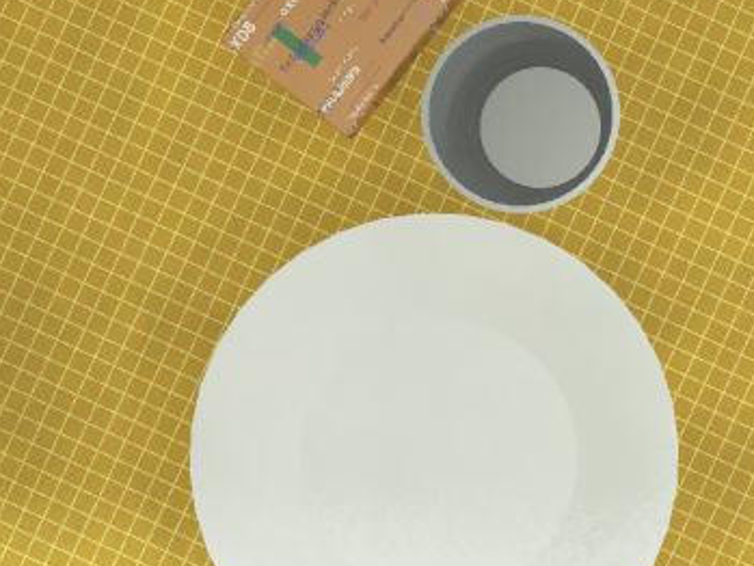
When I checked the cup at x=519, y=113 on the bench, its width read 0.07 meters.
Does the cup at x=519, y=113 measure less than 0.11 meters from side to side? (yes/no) yes
